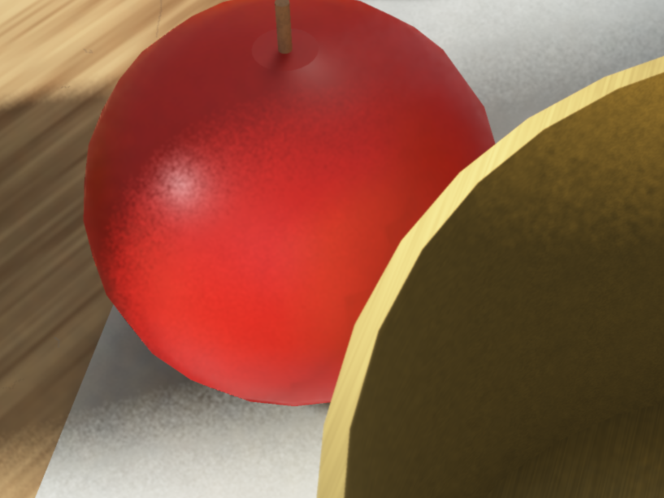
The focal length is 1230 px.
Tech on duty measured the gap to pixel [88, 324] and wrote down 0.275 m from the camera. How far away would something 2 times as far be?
That would be 0.55 m.
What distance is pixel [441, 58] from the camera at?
In camera coordinates, pixel [441, 58] has a depth of 0.232 m.
